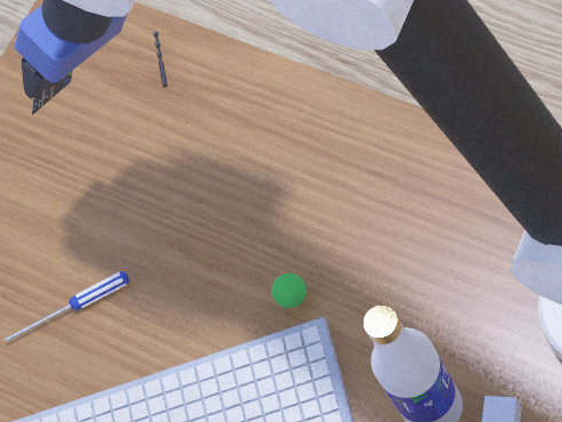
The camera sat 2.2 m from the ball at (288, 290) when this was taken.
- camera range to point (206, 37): 2.44 m
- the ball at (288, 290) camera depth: 2.2 m
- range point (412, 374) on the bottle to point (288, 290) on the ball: 0.29 m
